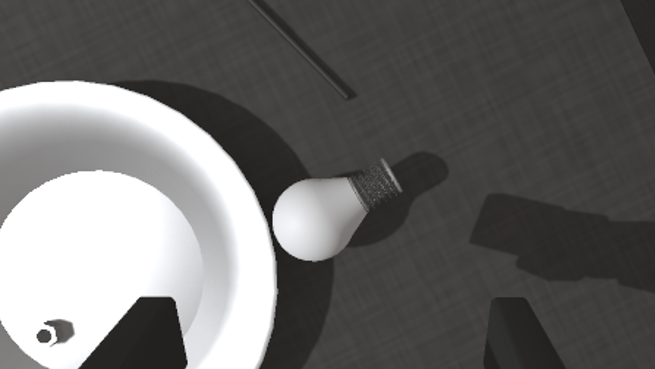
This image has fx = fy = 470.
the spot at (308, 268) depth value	214 millimeters.
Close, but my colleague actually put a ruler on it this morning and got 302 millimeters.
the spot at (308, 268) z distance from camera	302 millimeters.
